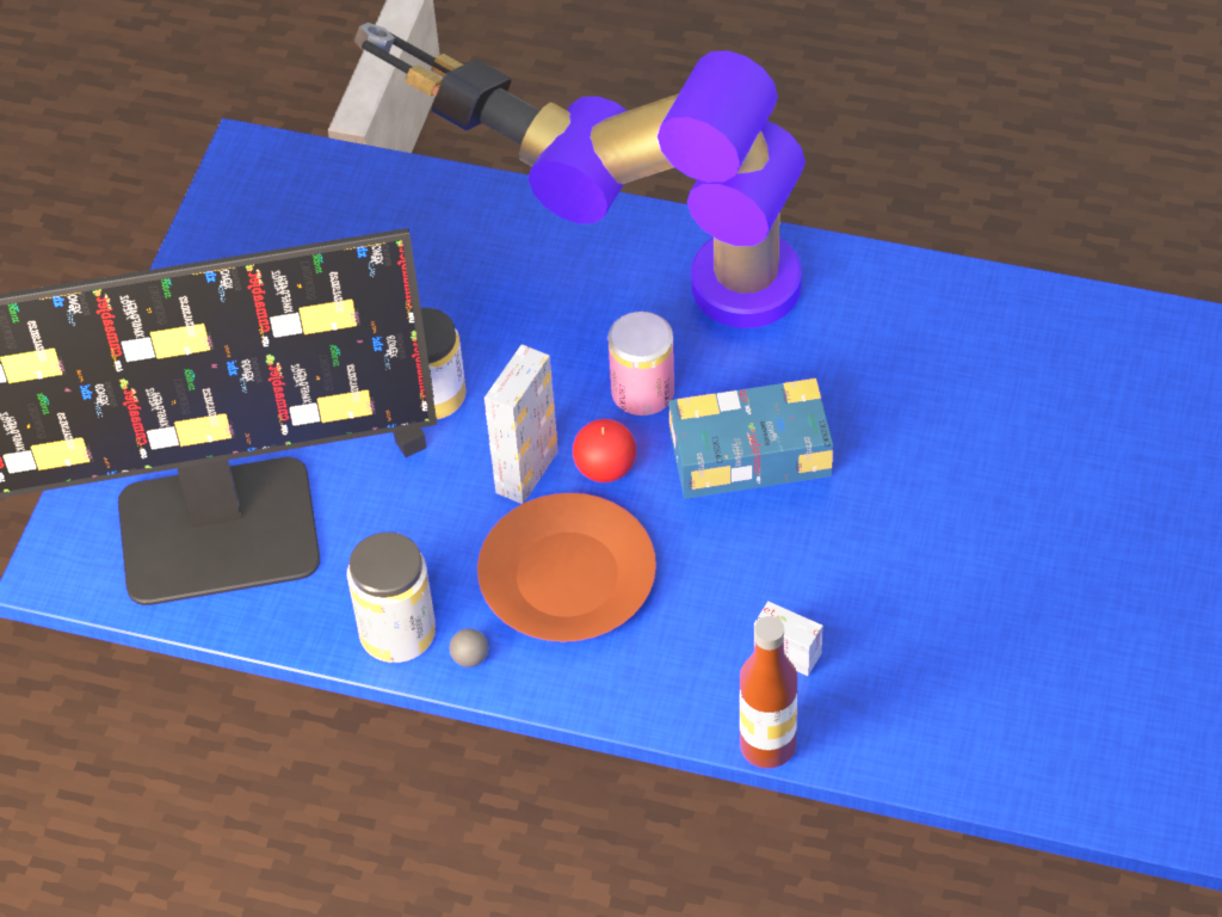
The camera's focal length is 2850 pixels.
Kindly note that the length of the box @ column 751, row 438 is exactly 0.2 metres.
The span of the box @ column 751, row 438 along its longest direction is 0.2 metres.
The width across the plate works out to 0.2 metres.
